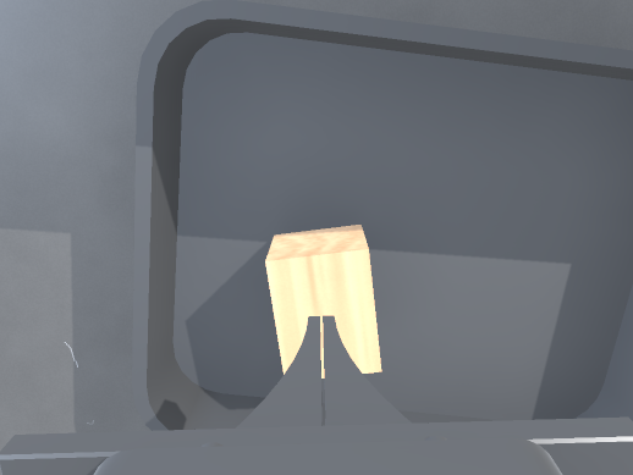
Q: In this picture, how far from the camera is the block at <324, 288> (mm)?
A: 189 mm
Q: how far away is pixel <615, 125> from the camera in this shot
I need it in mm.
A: 211 mm
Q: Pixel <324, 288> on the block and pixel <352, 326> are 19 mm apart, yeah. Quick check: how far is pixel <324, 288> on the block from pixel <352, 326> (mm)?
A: 19 mm
